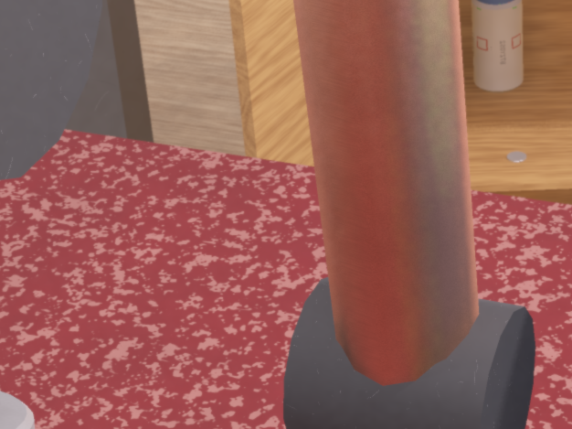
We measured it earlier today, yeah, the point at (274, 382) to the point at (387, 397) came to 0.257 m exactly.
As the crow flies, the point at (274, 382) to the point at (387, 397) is 0.257 m.
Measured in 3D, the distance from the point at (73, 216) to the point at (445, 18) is 0.568 m.
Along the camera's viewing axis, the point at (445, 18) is 0.718 m out.
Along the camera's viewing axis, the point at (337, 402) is 0.824 m out.
